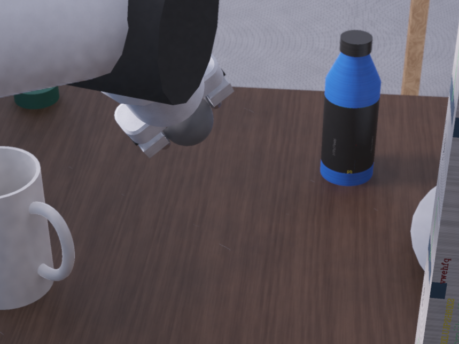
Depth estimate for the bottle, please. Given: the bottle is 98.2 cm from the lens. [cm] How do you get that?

Depth = 98.2 cm, as given
Answer: 98.2 cm
